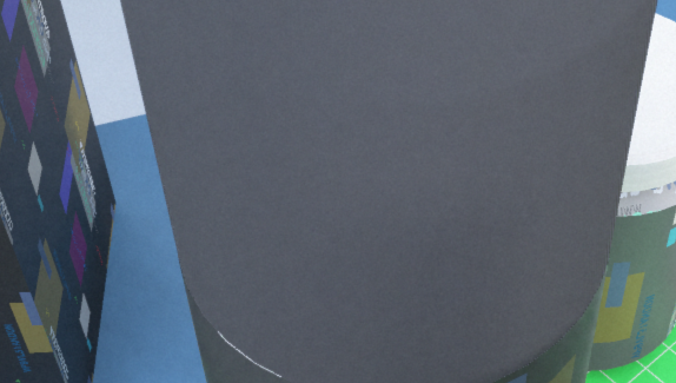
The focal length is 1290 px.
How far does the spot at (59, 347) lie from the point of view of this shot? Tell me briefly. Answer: Looks like 0.38 m.
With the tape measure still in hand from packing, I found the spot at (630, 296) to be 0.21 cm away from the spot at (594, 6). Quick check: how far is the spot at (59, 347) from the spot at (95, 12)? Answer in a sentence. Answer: My estimate is 1.351 m.
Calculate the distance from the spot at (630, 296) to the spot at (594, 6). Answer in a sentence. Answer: I think there's been a mix-up: it looks like 0.214 m, not 0.21 cm.
